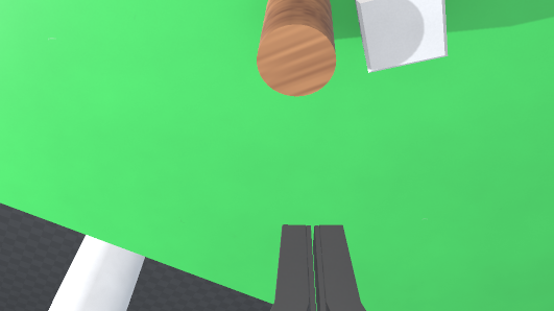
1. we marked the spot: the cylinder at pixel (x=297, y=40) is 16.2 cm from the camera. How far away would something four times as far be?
64.8 cm.
